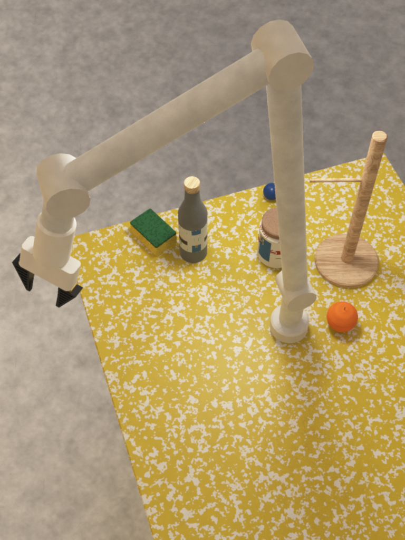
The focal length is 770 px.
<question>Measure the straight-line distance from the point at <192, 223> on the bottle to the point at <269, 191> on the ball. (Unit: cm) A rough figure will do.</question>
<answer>Roughly 26 cm</answer>
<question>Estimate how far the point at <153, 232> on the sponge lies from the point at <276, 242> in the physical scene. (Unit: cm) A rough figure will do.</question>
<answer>Roughly 27 cm</answer>
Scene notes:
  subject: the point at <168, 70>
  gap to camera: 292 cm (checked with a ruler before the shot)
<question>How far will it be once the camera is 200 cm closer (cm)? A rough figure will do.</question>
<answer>92 cm</answer>
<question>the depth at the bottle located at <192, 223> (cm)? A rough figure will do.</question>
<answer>Roughly 149 cm</answer>
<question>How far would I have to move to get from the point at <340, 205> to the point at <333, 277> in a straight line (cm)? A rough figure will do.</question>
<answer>Roughly 20 cm</answer>
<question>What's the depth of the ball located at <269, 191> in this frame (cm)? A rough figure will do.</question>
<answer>Roughly 167 cm</answer>
